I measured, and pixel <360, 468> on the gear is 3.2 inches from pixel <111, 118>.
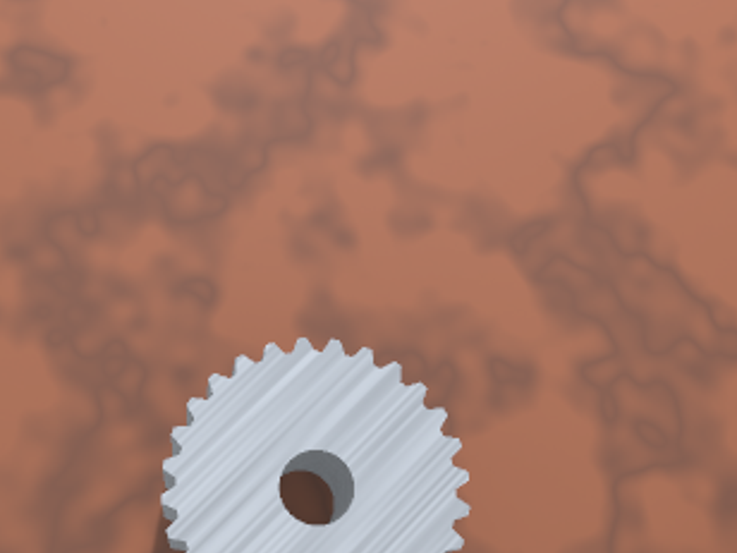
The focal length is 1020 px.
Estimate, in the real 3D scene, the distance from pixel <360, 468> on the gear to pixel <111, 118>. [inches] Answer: 3.2 inches.
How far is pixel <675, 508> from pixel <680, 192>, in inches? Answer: 2.3 inches.
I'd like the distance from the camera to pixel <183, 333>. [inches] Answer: 6.9 inches.
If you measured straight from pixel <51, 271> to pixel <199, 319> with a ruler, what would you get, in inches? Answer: 1.1 inches.
